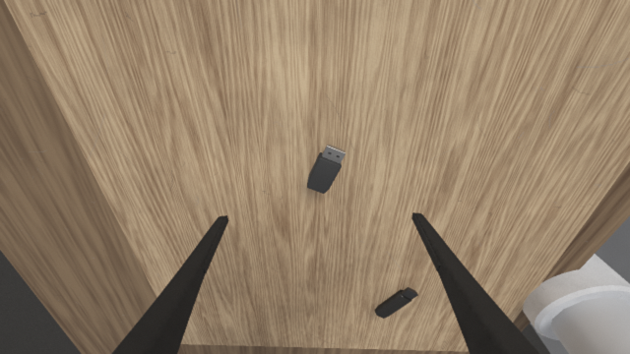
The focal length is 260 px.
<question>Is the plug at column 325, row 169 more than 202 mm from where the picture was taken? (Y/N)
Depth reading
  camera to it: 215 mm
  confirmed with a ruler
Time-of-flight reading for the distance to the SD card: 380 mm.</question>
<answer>Y.</answer>
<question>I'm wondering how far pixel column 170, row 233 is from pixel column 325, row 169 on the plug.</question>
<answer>I get 183 mm.</answer>
